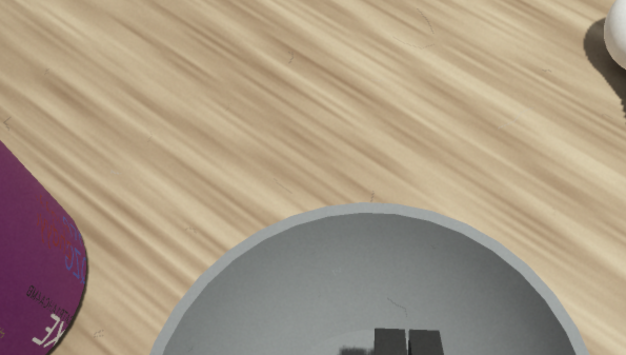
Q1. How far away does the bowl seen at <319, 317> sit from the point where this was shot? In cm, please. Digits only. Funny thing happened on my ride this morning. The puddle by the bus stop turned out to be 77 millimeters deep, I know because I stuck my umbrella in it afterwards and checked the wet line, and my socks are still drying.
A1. 18.9

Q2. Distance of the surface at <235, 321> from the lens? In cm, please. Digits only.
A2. 17.9

